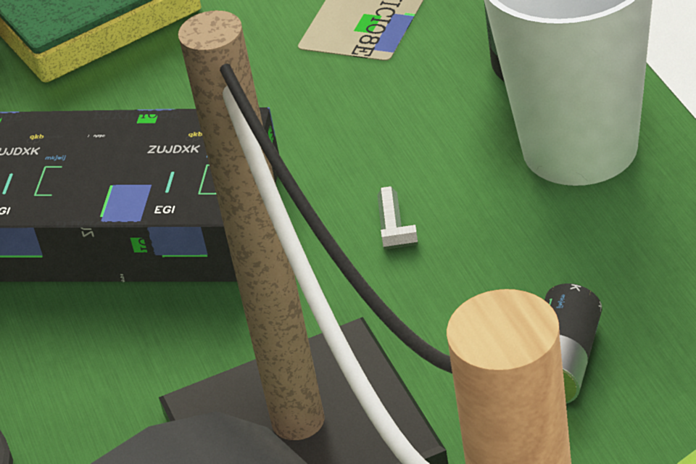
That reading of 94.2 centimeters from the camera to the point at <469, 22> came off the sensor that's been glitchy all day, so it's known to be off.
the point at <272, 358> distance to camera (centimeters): 82.4
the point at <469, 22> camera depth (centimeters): 108.2
